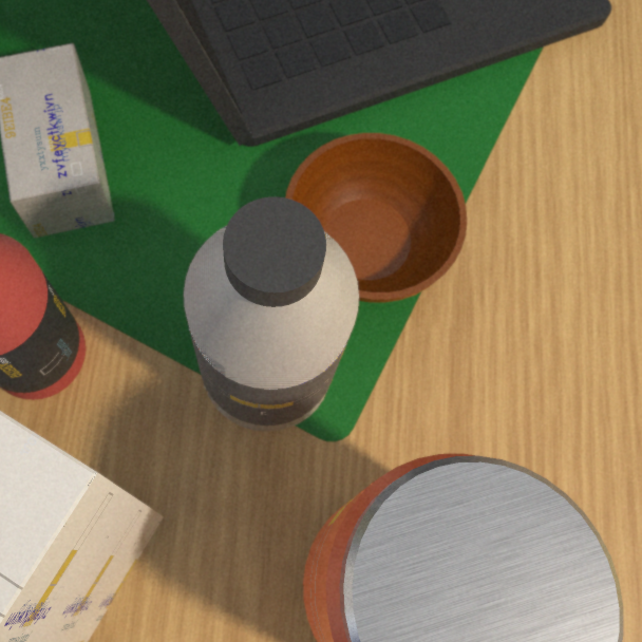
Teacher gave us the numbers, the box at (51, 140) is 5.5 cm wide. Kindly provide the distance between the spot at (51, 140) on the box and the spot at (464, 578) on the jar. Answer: 33.3 cm
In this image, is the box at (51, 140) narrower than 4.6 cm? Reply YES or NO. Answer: NO
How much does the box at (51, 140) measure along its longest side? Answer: 11.2 cm
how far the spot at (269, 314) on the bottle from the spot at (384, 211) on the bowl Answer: 21.6 cm
